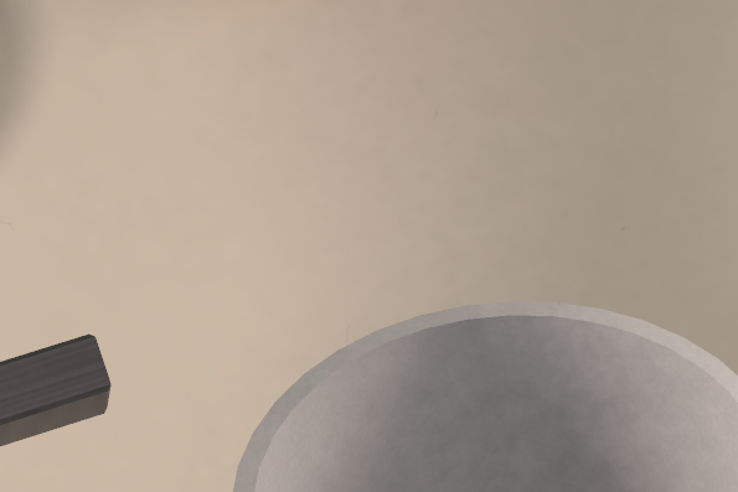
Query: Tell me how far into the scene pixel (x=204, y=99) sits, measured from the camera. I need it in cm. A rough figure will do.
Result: Looks like 61 centimetres.
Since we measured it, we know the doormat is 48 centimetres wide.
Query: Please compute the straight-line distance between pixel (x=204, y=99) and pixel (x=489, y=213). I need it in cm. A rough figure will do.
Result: Close to 7 centimetres.
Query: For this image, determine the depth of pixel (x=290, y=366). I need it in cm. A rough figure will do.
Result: It's 55 centimetres away.
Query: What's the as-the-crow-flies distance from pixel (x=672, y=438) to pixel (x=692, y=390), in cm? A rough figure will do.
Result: 1 centimetre or so.
